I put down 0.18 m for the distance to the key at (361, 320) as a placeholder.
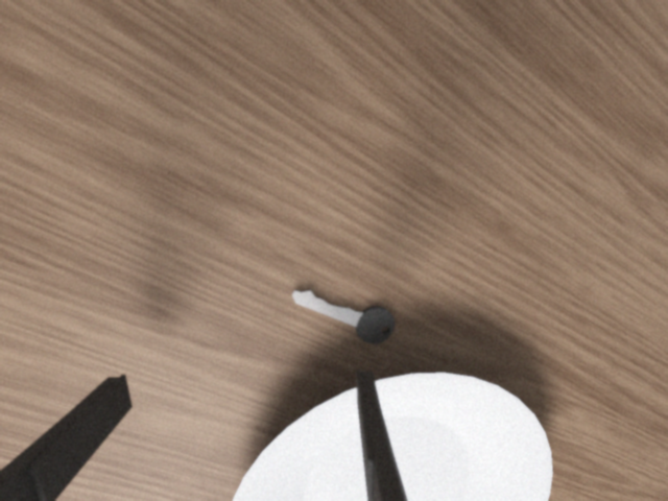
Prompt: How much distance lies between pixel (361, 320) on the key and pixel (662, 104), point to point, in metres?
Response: Approx. 0.17 m

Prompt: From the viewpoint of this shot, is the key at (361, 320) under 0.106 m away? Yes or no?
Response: No

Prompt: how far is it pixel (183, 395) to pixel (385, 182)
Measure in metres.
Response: Approx. 0.129 m

